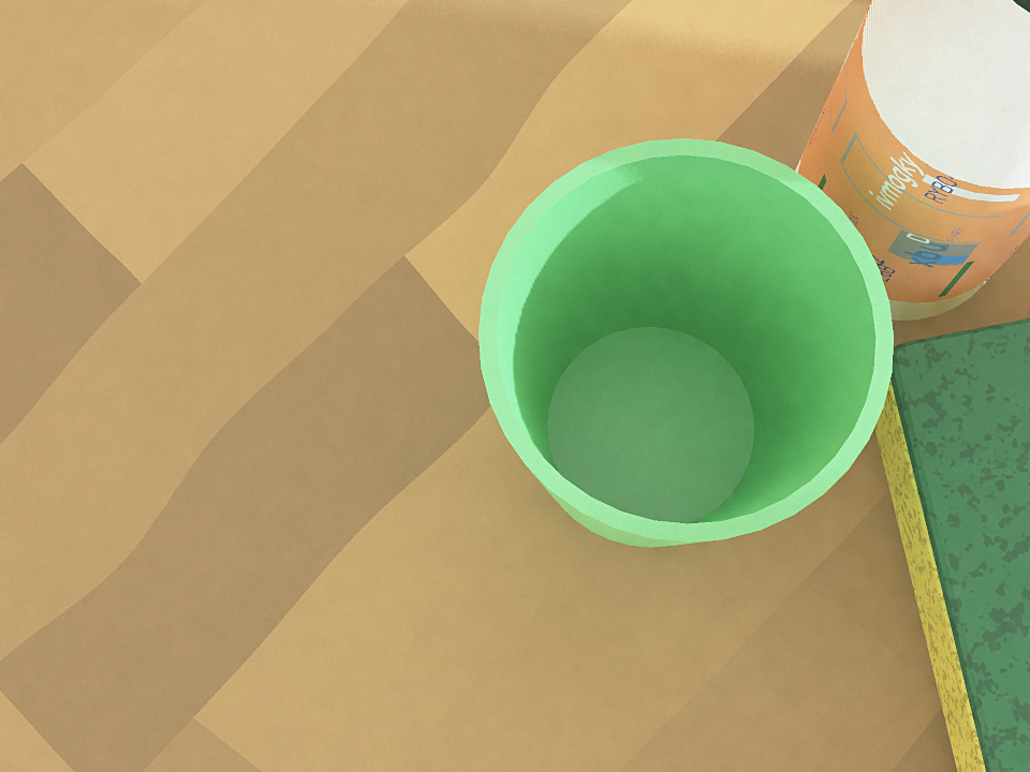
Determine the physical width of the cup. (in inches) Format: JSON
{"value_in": 2.7}
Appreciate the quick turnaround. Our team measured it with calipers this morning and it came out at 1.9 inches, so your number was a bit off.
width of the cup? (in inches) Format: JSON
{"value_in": 1.9}
